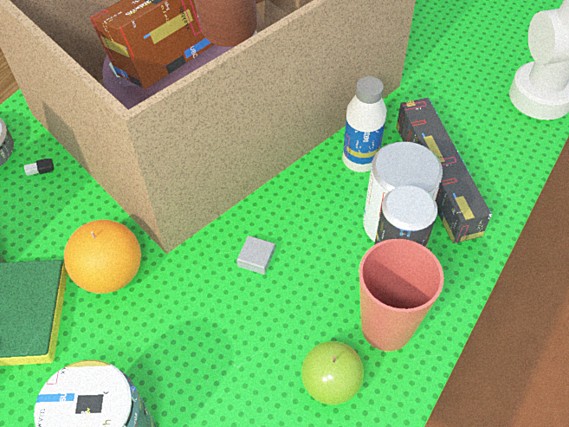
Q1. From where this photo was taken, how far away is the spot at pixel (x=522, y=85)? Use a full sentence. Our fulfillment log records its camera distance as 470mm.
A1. The range from the camera to the spot at pixel (x=522, y=85) is 470mm.

